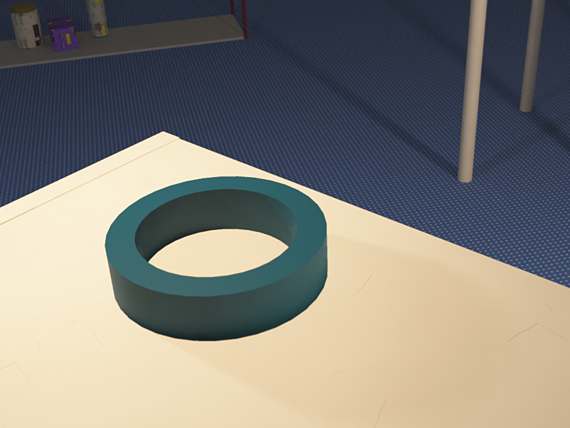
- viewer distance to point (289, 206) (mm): 390
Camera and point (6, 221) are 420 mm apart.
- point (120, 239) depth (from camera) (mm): 357
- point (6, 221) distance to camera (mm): 420
